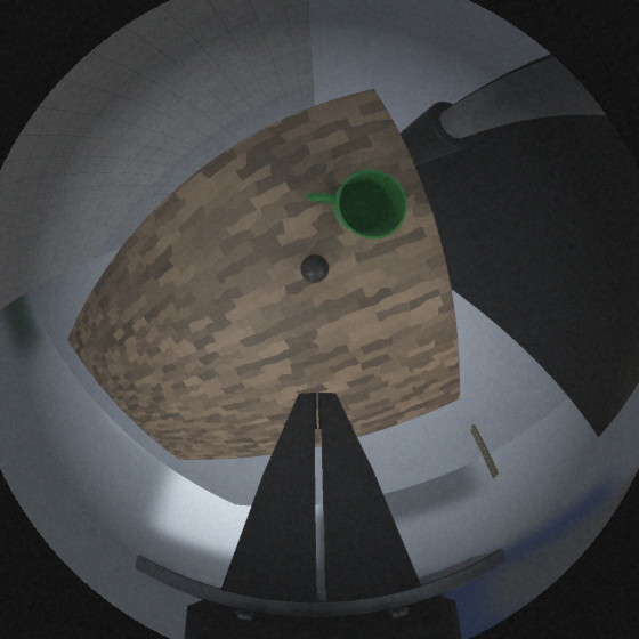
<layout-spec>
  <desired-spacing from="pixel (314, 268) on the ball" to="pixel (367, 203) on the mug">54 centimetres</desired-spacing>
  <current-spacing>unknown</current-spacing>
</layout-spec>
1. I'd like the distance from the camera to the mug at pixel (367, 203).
approximately 29 centimetres
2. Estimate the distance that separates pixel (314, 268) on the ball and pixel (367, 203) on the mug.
approximately 13 centimetres
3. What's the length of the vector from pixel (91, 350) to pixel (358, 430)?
approximately 90 centimetres
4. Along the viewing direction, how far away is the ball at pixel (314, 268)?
approximately 30 centimetres
